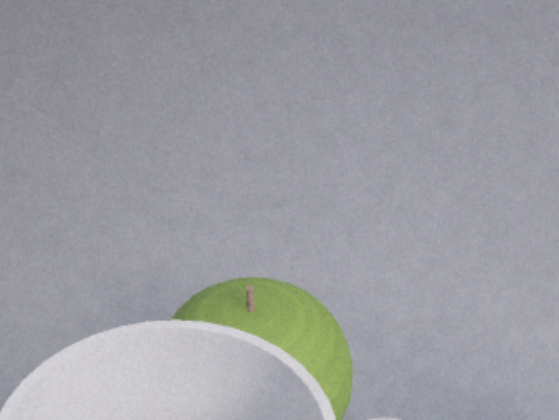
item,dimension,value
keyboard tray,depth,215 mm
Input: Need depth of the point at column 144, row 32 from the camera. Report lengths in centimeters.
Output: I'd estimate 73.4 centimetres.
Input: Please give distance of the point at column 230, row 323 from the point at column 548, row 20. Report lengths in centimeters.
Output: 30.6 centimetres or so.
